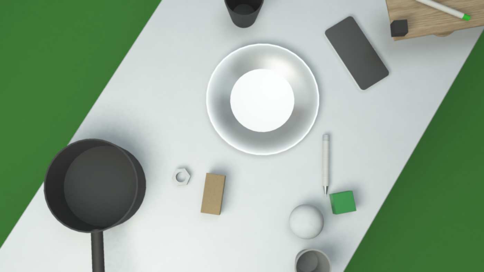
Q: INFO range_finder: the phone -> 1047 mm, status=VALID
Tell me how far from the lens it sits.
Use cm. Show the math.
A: Distance ≈ 104.7 cm (given)
No estimate is needed, so the answer is 104.7 cm.
